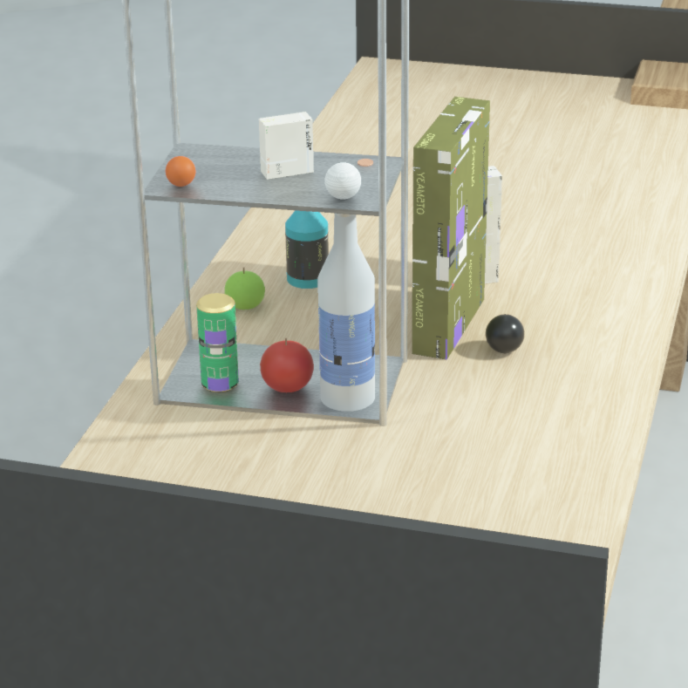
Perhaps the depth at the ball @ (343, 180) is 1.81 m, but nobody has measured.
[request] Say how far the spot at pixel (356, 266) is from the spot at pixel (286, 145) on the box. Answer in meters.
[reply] 0.18
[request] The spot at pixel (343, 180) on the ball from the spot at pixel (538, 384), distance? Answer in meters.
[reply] 0.45
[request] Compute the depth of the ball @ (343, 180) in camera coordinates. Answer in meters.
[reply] 2.28
